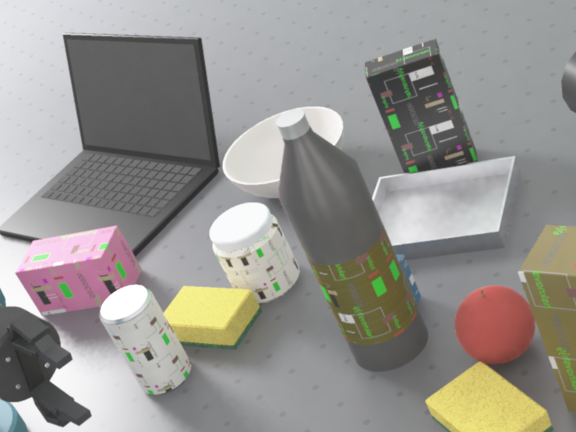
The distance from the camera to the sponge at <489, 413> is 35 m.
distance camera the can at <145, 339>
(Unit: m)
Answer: 1.52 m or so.
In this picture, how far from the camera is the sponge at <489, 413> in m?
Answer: About 1.31 m, going by the photo. Is 35 m a typo?
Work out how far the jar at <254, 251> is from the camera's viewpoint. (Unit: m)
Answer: Estimated at 1.59 m.
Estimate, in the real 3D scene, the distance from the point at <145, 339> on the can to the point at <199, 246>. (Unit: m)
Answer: Somewhere around 0.3 m.
